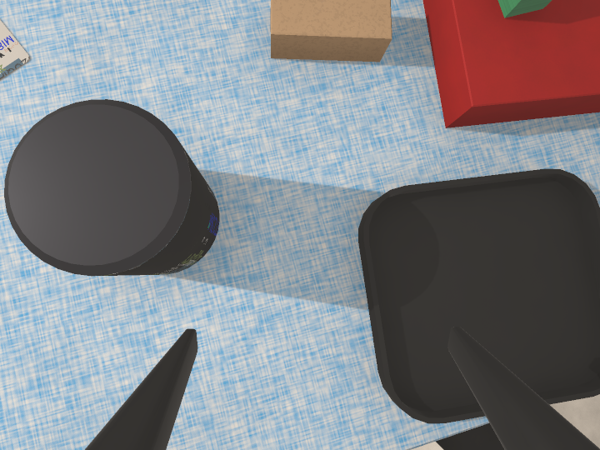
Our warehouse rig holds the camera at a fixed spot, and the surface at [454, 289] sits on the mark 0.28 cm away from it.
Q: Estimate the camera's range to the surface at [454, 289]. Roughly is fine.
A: That 0.28 cm doesn't fit this picture. I'd estimate 0.28 m.
